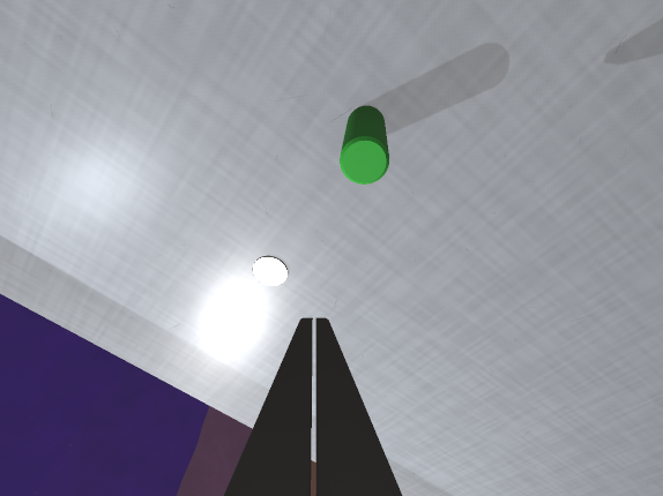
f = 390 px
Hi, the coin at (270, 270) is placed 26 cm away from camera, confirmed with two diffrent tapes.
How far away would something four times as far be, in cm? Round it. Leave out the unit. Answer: 104
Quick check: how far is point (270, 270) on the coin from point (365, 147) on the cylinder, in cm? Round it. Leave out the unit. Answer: 13
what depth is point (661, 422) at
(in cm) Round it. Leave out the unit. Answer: 31
